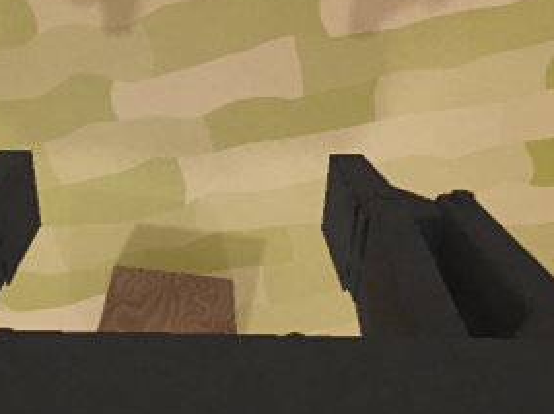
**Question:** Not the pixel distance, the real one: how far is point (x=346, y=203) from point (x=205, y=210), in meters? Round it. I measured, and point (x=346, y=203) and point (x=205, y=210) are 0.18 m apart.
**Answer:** 0.18

